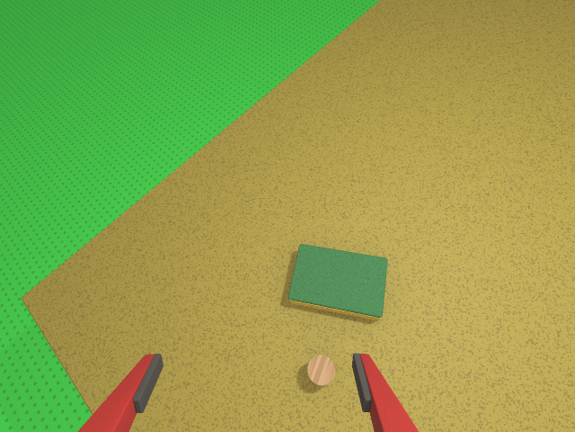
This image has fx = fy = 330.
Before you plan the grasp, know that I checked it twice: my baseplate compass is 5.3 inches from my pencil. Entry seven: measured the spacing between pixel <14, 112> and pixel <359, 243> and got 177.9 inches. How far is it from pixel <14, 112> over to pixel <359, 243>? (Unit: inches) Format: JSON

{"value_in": 177.9}

